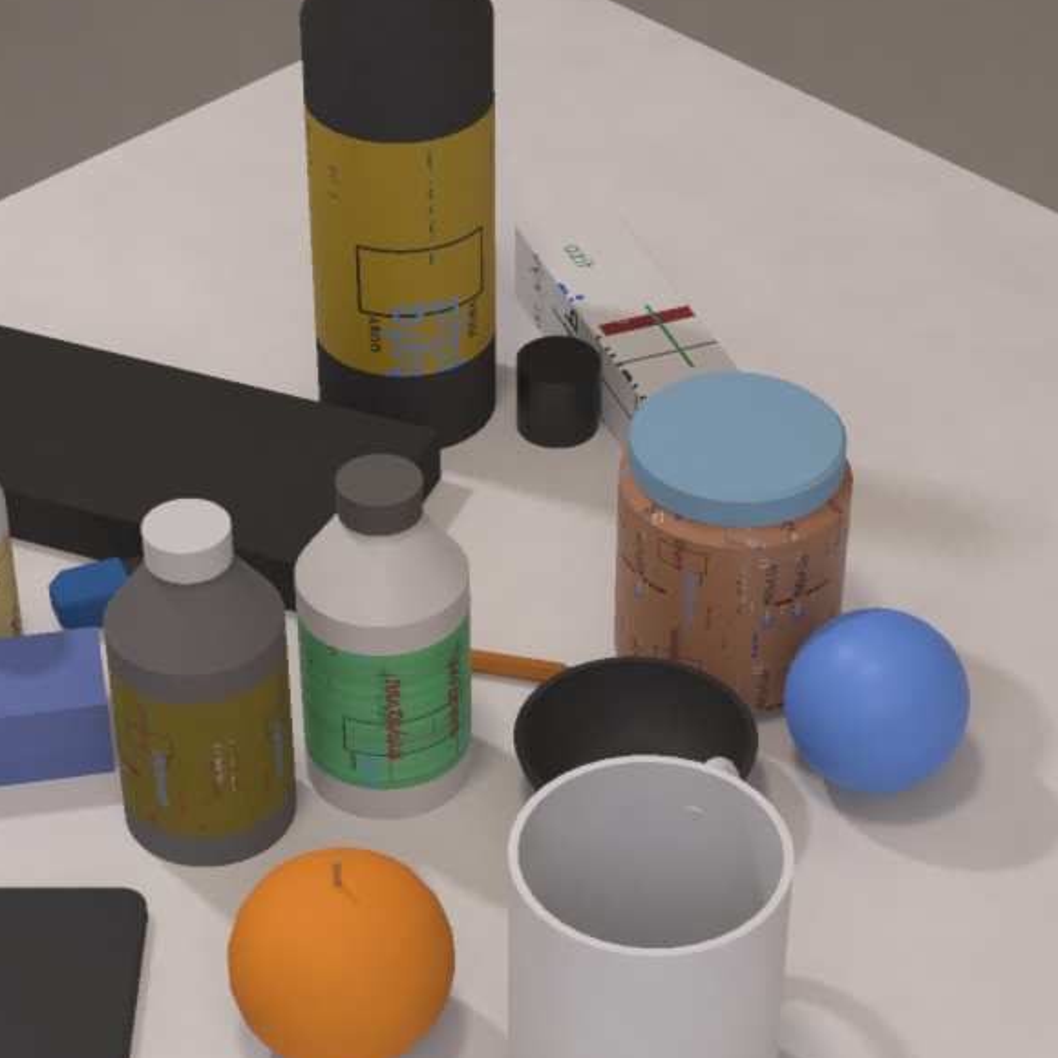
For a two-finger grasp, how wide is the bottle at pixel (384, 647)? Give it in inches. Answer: about 2.4 inches
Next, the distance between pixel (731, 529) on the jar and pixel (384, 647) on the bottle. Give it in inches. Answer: about 5.3 inches
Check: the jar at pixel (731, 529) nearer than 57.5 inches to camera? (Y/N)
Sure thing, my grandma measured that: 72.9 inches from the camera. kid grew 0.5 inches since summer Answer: N
